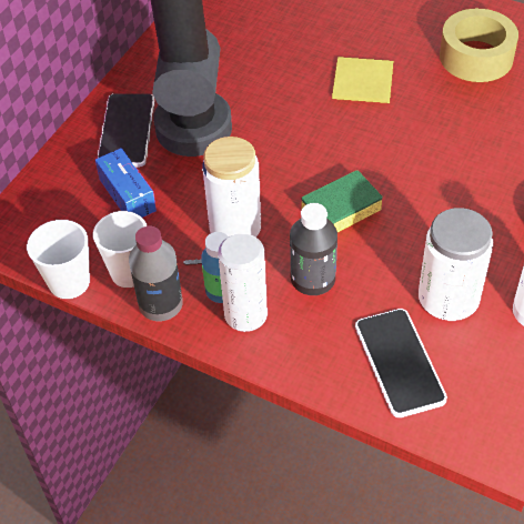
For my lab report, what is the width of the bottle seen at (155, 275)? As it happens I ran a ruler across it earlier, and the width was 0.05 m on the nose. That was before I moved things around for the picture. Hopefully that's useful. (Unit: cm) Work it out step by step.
Physical size = 5.0 cm (given)
Answer: 5.0 cm
